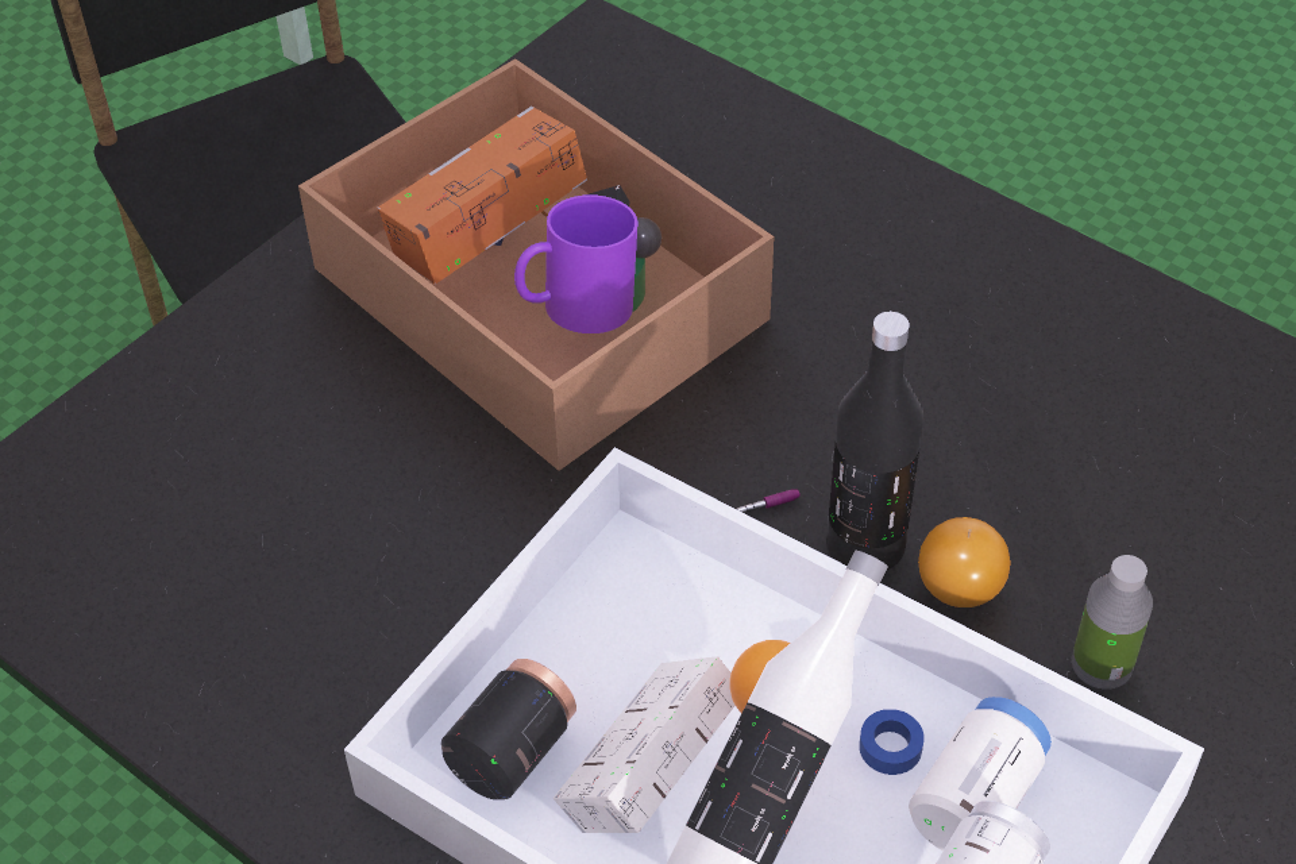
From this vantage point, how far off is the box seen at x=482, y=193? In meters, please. About 1.99 metres.
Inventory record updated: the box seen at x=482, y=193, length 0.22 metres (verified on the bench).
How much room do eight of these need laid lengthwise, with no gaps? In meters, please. Going by the figure you gave, it's 1.76 metres.
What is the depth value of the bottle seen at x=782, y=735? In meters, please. The camera is 1.51 metres from the bottle seen at x=782, y=735.
